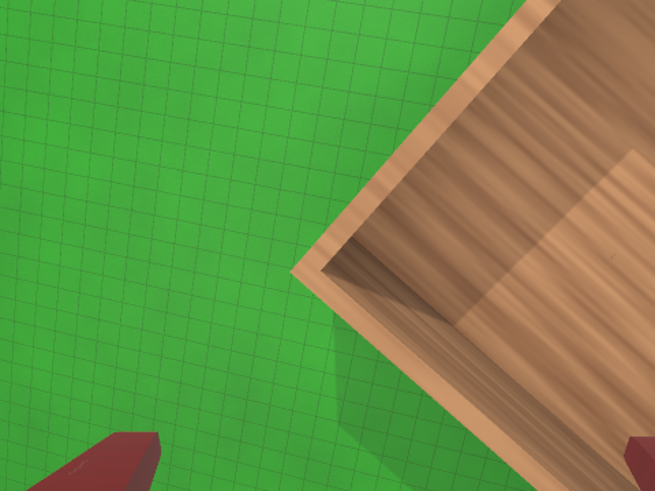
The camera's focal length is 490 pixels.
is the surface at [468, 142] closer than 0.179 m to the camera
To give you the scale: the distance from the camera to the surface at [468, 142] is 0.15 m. Yes.
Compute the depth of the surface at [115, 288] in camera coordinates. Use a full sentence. The range from the camera to the surface at [115, 288] is 0.18 m.
